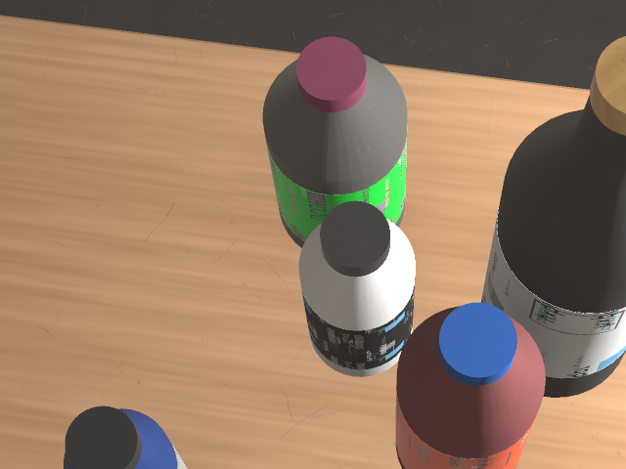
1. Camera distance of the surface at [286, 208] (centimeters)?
79.6 centimetres
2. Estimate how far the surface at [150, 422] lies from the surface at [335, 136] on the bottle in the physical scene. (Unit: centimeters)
14.9 centimetres
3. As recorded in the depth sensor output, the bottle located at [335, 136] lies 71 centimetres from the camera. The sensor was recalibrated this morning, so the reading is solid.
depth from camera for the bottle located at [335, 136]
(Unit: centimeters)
71 centimetres
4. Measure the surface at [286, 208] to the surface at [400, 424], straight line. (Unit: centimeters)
13.7 centimetres
